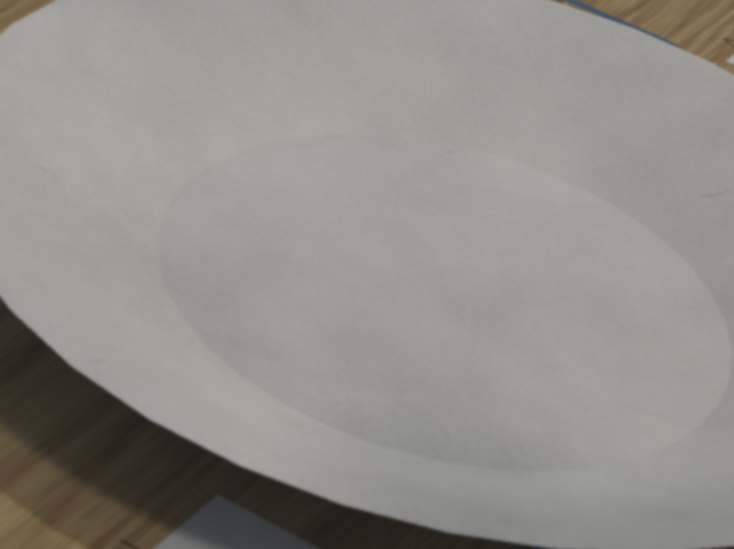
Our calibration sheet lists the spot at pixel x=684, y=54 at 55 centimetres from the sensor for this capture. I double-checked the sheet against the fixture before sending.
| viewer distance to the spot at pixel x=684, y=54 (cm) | 55 |
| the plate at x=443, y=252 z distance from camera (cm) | 49.7 |
